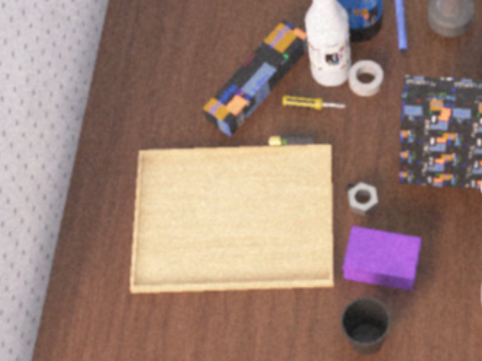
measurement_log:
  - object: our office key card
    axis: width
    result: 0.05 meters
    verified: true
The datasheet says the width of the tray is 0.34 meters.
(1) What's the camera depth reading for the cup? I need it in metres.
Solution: approx. 1.95 meters
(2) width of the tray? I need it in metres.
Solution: 0.34 meters
